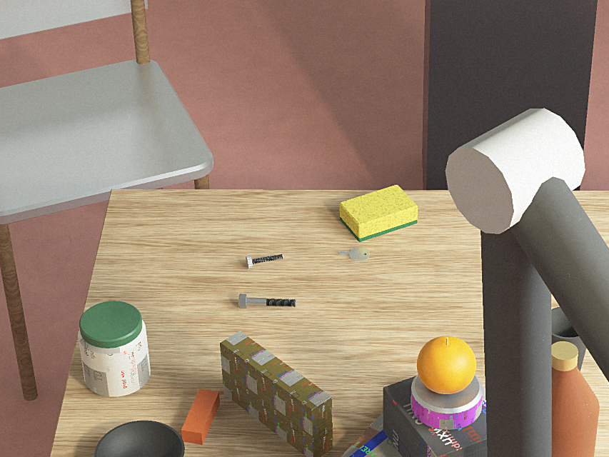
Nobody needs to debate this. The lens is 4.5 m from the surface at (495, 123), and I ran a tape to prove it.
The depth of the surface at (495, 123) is 4.5 m.
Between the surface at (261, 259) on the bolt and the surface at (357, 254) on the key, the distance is 0.19 m.
